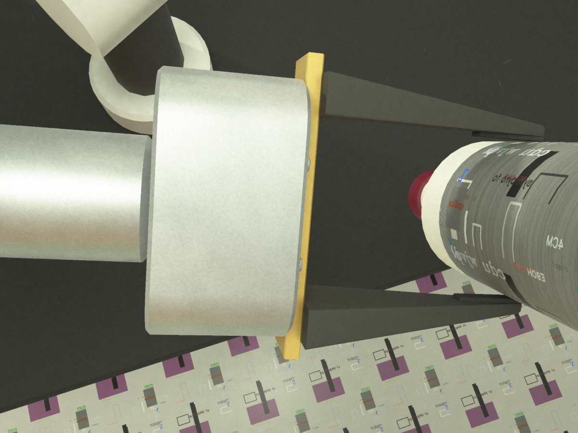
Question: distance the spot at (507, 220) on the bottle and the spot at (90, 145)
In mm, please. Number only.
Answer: 139

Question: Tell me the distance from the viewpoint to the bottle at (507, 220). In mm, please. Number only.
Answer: 189

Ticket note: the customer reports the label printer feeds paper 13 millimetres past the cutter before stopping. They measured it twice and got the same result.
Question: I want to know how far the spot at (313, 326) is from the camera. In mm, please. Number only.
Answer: 198

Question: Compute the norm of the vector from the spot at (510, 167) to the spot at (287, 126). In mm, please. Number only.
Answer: 84

